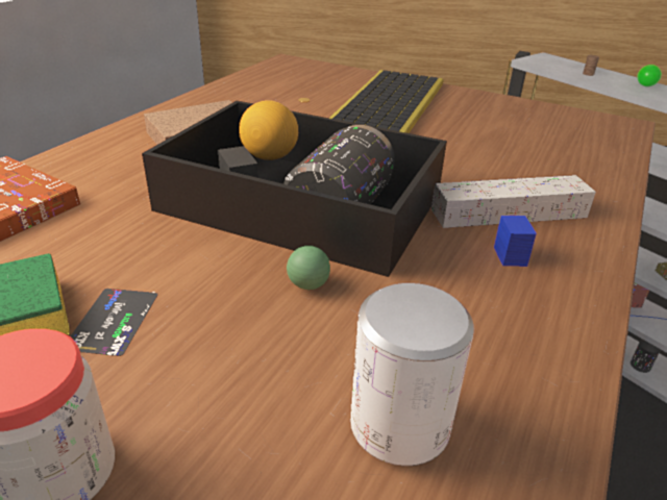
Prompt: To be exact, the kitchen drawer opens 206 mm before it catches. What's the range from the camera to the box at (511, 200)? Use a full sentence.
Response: The distance between the lens and the box at (511, 200) is 657 mm.

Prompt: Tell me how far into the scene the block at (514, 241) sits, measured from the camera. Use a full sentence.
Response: The z-distance from the camera to the block at (514, 241) is 583 mm.

